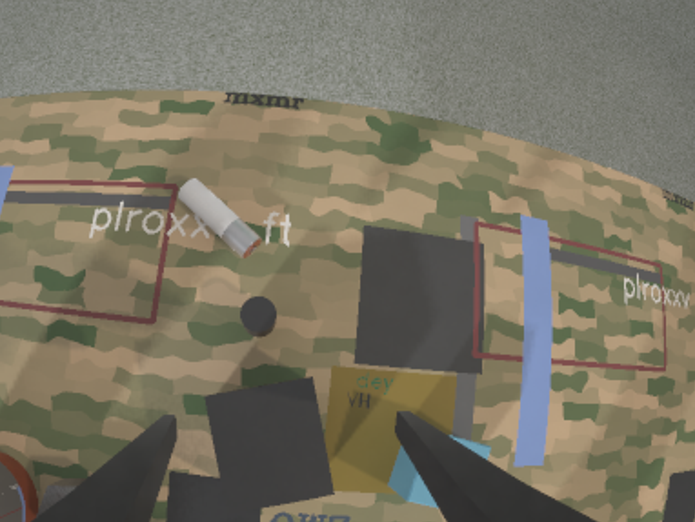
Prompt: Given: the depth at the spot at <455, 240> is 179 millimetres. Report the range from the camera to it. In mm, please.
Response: 179

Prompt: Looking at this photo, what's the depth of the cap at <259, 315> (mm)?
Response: 140

